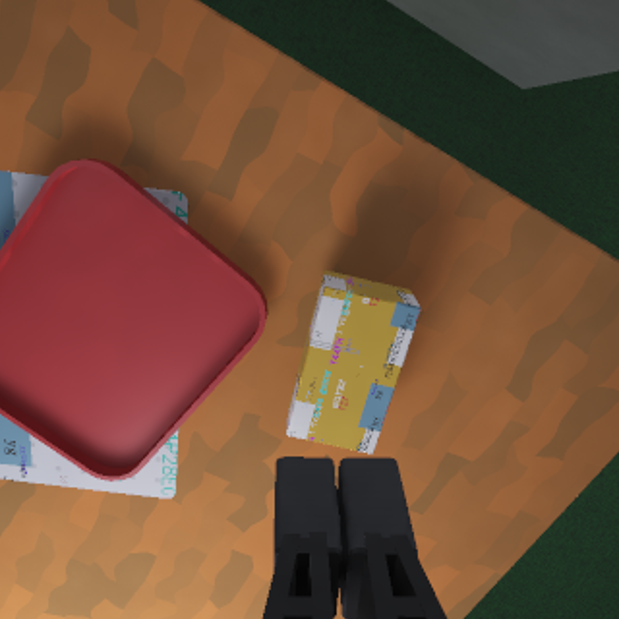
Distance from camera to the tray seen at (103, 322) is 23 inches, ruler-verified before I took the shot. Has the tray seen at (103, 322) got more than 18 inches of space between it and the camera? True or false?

true

